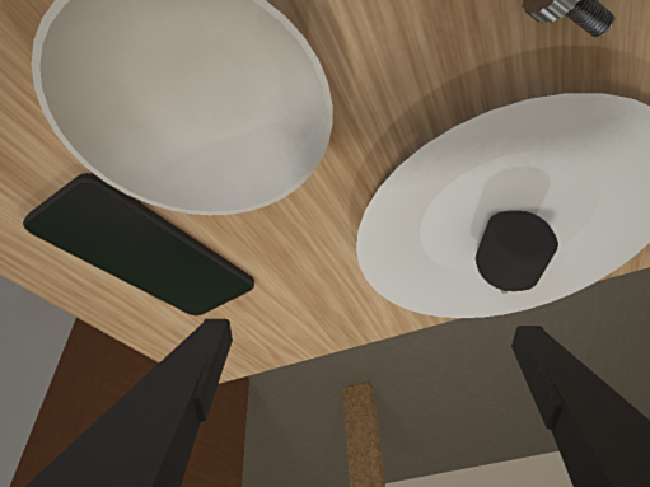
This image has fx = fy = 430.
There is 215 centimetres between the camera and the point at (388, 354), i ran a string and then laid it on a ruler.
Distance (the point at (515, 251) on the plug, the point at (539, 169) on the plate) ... 6 centimetres
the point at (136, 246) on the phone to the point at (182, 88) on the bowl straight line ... 13 centimetres
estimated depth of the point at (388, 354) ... 215 centimetres
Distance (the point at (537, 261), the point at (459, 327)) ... 182 centimetres
